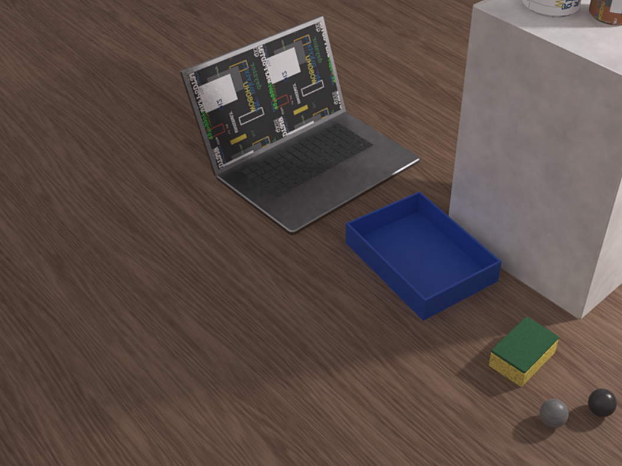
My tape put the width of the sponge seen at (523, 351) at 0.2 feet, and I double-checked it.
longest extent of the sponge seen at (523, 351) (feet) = 0.3
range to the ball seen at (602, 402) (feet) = 3.4
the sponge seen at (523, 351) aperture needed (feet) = 0.2
